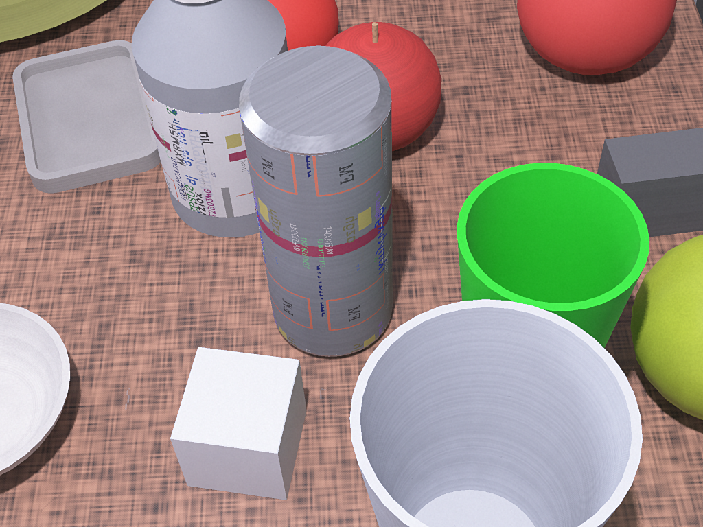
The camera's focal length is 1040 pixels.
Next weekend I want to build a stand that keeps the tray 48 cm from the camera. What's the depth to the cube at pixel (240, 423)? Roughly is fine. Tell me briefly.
The camera is 39 cm from the cube at pixel (240, 423).
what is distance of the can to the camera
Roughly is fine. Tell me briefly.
Approximately 36 cm.
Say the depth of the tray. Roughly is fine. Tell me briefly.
About 54 cm.
